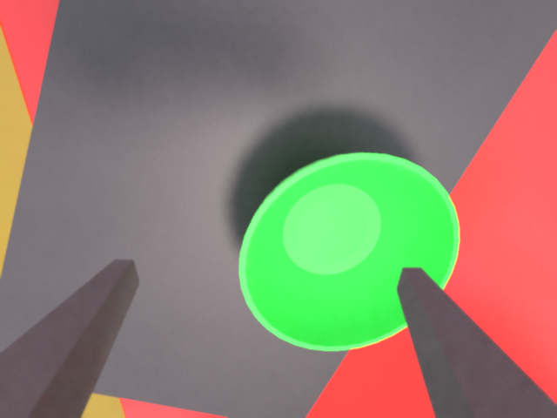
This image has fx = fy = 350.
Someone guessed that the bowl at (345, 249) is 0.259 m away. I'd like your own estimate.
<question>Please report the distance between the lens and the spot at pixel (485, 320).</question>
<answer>That's 0.272 m.</answer>
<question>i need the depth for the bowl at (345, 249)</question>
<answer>Its depth is about 0.222 m.</answer>
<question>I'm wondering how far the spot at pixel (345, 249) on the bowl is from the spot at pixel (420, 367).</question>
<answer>Estimated: 0.14 m.</answer>
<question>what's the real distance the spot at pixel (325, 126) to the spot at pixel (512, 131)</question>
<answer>Somewhere around 0.118 m.</answer>
